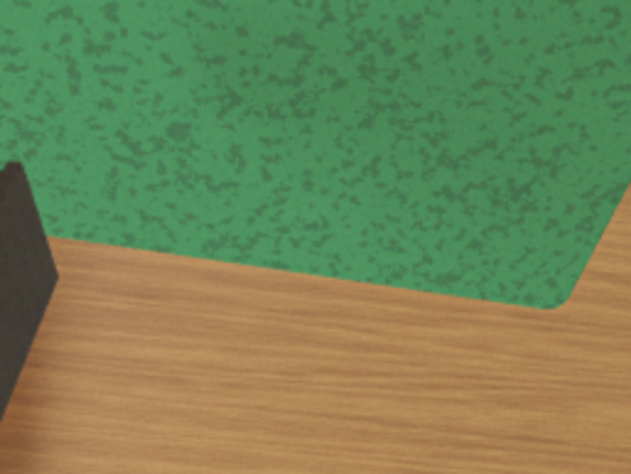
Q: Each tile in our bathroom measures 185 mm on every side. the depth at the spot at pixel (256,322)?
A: approximately 198 mm
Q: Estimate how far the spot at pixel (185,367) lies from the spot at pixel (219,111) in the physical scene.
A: approximately 107 mm
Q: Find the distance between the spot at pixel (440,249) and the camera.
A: approximately 131 mm
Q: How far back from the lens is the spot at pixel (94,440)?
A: approximately 232 mm
